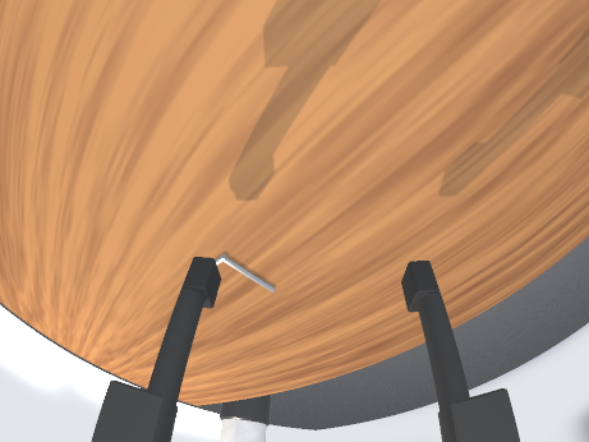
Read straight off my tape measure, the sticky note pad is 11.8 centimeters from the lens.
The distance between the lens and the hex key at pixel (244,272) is 14.5 centimeters.
